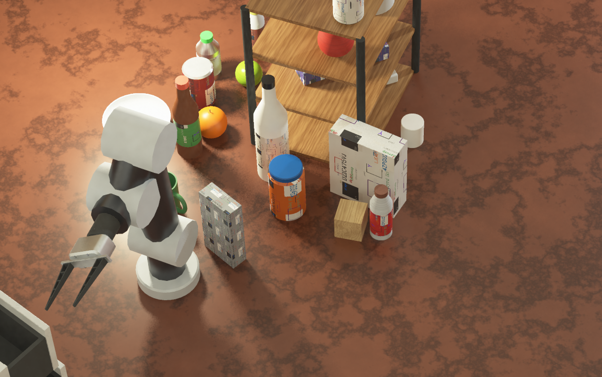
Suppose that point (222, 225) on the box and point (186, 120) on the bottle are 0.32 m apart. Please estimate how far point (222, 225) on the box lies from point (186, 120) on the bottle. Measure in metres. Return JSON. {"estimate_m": 0.32}
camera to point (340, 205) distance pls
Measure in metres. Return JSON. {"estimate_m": 3.86}
